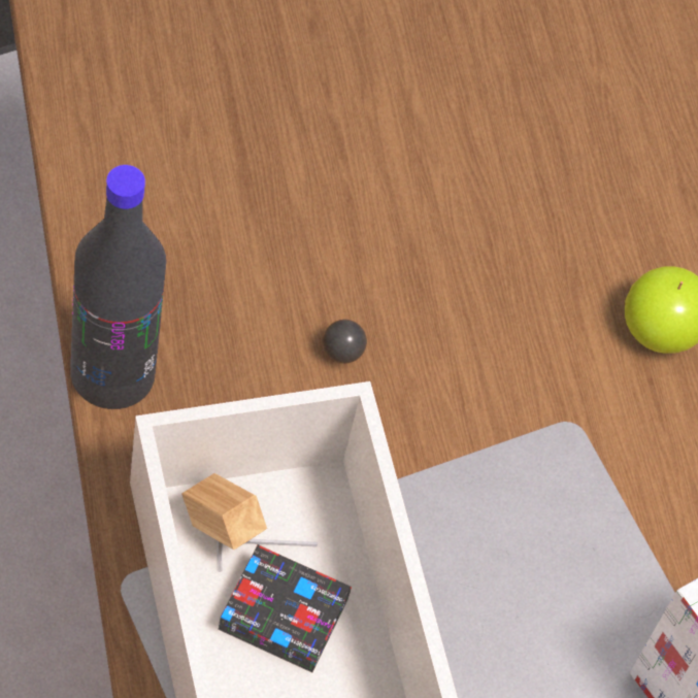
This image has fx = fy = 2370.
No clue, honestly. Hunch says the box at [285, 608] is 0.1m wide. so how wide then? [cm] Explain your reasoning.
Distance ≈ 197.2 cm
Edge pixels: (237, 586), (332, 630)
Size in pixels = sqrt((332 - 237)^2 + (630 - 586)^2) = 105 px
Physical size = distance * size in pixels / focal length = 197.2 * 105 / 2370 = 8.7 cm
